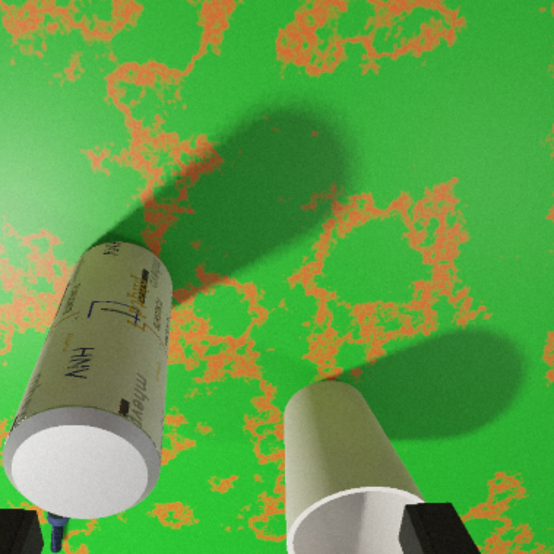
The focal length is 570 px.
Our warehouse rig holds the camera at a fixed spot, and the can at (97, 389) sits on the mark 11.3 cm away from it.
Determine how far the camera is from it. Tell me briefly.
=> The camera is 11.3 cm from the can at (97, 389).
